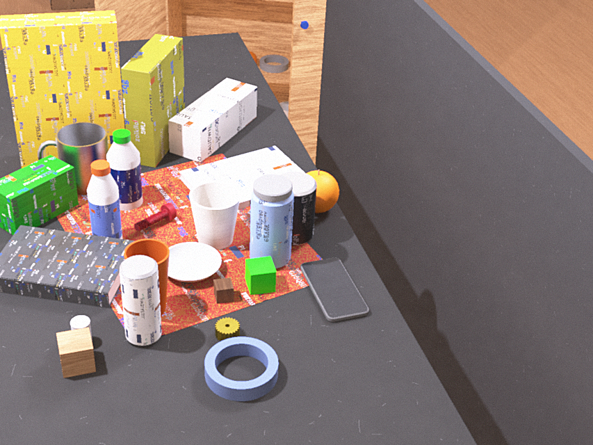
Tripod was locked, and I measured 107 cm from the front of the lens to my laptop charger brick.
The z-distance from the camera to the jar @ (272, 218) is 140 cm.
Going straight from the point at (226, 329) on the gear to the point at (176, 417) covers 17 cm.
